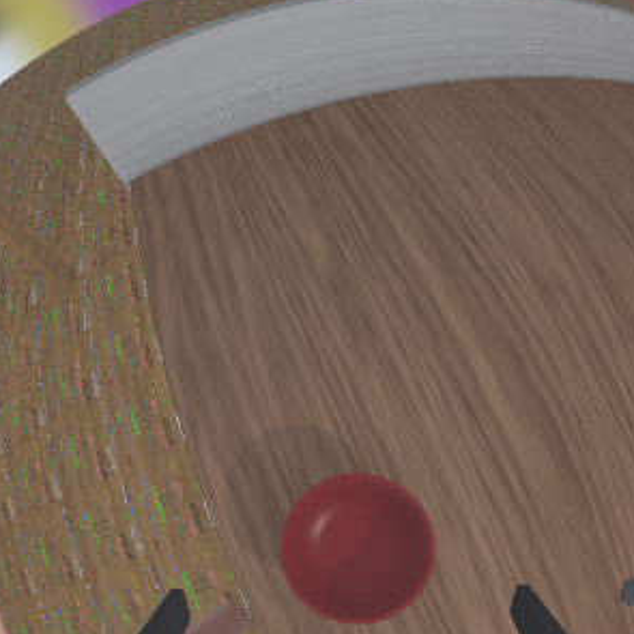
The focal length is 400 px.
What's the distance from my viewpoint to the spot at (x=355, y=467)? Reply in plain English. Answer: Estimated at 22.5 cm.
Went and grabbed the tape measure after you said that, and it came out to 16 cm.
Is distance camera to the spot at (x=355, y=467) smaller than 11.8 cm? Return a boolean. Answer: False
